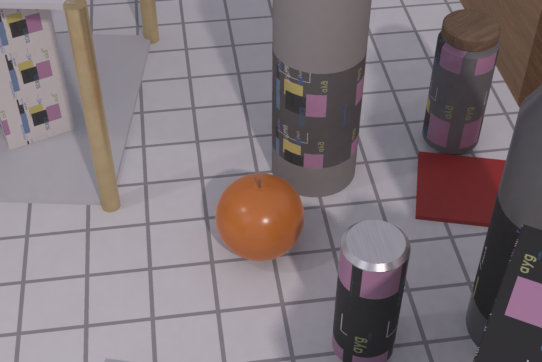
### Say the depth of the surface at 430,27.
109.5cm

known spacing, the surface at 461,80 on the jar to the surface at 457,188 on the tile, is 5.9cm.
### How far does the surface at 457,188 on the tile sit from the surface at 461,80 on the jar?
5.9cm

